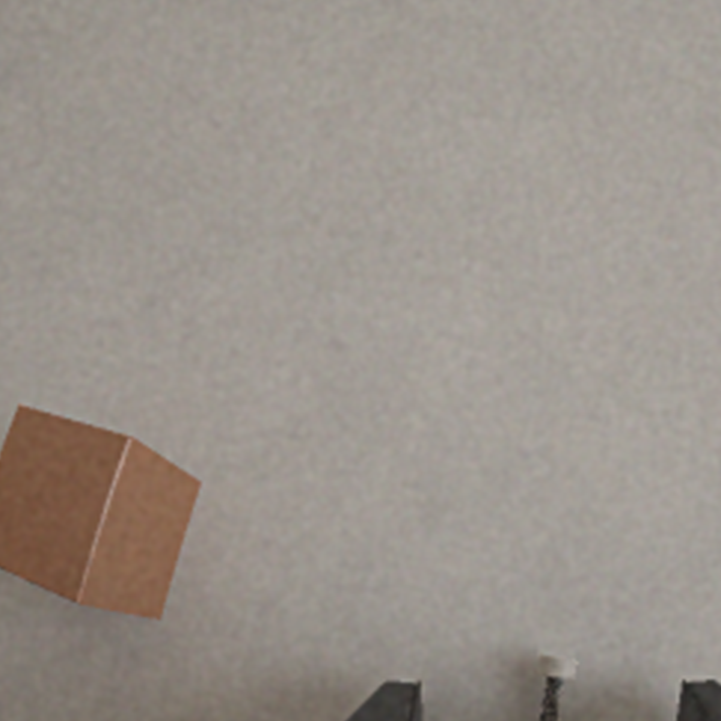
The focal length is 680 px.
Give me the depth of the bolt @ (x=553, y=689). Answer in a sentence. The bolt @ (x=553, y=689) has a depth from the camera of 11.5 cm.
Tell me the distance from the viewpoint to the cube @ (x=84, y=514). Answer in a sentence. The depth of the cube @ (x=84, y=514) is 12.1 cm.
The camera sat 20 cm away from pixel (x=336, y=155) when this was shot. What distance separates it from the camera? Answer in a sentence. The depth of pixel (x=336, y=155) is 20 cm.
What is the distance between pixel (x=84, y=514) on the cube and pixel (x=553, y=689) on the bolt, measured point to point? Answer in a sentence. Pixel (x=84, y=514) on the cube and pixel (x=553, y=689) on the bolt are 10 cm apart.
